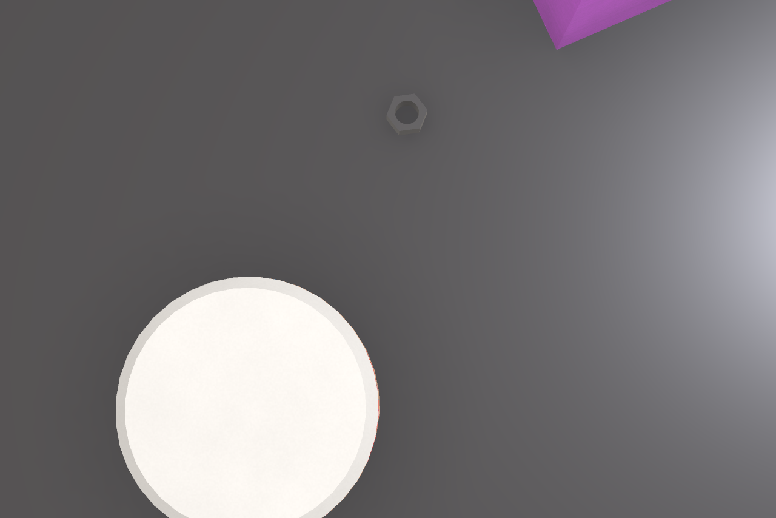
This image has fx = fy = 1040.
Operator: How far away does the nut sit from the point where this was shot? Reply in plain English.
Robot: Looks like 373 mm.
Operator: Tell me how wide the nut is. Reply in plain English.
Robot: About 13 mm across.
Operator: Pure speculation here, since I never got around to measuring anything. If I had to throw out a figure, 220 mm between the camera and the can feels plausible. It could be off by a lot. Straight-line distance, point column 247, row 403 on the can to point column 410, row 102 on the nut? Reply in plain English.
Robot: I'd say 123 mm.
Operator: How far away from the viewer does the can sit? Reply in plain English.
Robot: It's 331 mm away.
